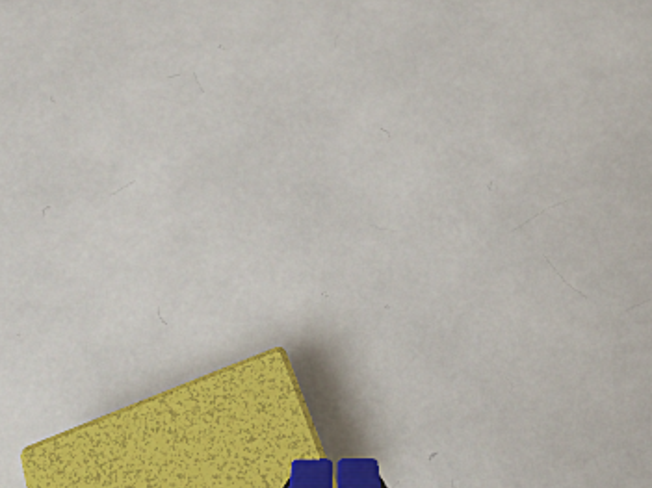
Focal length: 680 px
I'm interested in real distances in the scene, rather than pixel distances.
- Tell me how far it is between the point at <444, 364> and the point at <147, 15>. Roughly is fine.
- approx. 0.21 metres
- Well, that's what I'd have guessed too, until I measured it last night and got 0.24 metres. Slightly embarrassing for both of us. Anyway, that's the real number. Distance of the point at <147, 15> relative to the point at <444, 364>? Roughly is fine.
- 0.24 metres
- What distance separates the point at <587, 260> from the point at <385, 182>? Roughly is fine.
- approx. 0.1 metres
